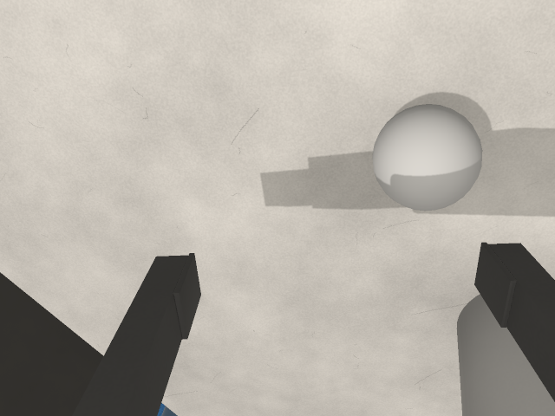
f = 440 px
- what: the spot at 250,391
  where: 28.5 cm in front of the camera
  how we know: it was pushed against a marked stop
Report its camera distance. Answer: 28.5 cm
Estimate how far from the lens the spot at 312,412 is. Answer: About 28.8 cm
